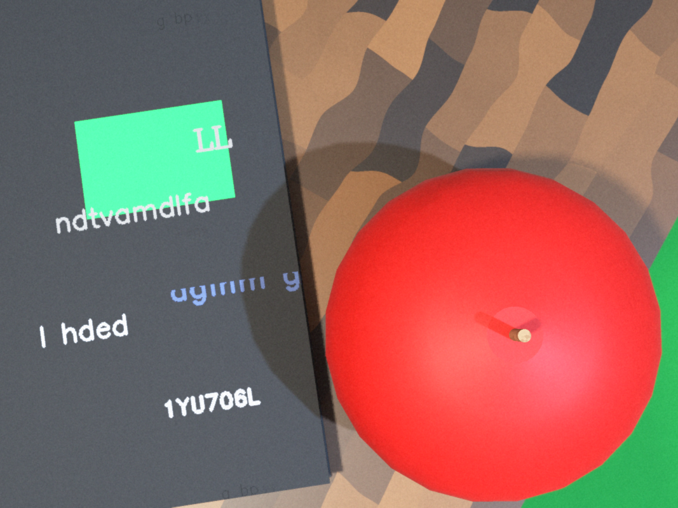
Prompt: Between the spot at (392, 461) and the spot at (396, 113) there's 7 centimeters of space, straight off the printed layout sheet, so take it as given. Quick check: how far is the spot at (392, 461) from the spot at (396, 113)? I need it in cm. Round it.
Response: 7

